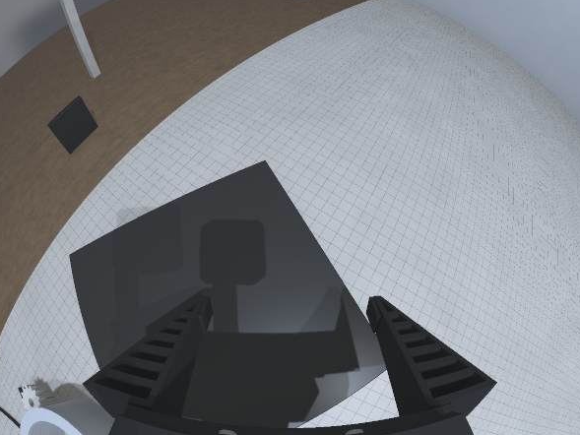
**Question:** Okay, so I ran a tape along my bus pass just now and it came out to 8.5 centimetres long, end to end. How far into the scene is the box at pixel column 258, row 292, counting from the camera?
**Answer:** 15.7 centimetres

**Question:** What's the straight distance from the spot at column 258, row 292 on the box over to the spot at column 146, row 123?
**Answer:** 129.2 centimetres

